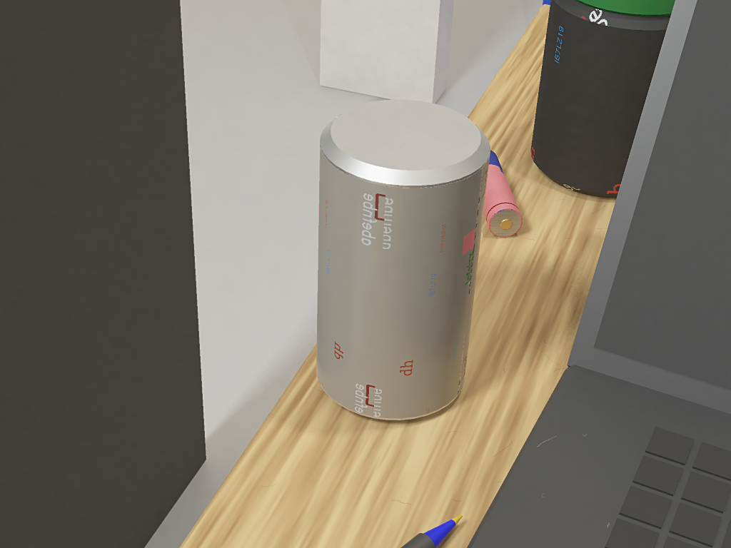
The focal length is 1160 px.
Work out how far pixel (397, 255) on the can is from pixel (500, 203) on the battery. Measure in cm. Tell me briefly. Roughly 18.1 cm.
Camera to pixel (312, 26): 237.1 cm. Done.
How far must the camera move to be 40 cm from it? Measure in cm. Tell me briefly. Going by the figure you gave, it's 197.1 cm.
